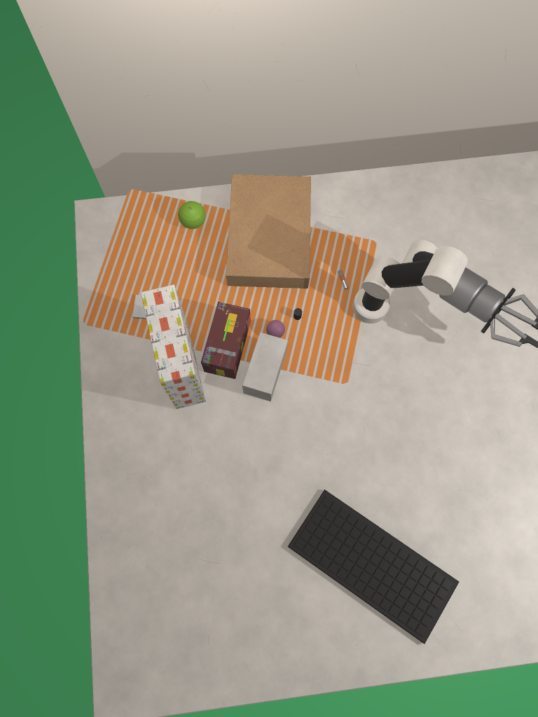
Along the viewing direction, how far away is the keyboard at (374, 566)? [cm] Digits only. 116
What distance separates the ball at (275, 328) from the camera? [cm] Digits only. 127.7
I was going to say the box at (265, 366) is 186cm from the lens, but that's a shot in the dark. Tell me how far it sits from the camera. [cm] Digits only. 122.7
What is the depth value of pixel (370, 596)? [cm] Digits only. 114.4
